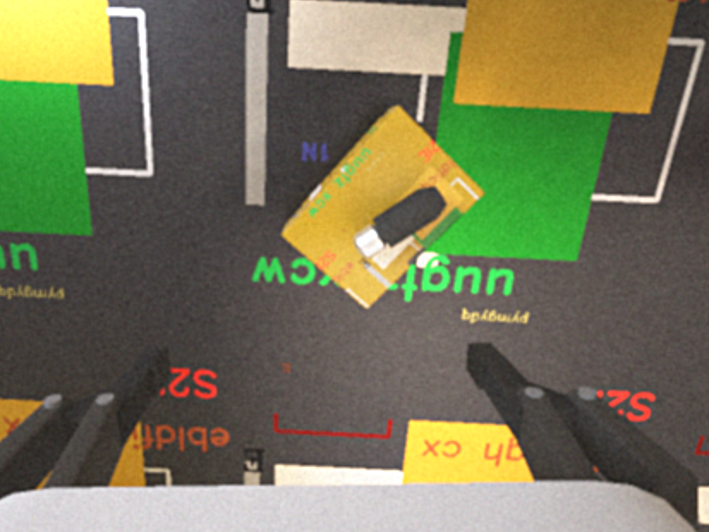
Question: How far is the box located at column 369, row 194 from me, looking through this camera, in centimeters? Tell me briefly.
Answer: It's roughly 23.4cm from the lens.

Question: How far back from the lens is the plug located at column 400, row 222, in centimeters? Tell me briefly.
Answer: 22.1cm.

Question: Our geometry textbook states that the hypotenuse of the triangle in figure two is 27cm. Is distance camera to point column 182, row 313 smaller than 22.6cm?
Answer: no

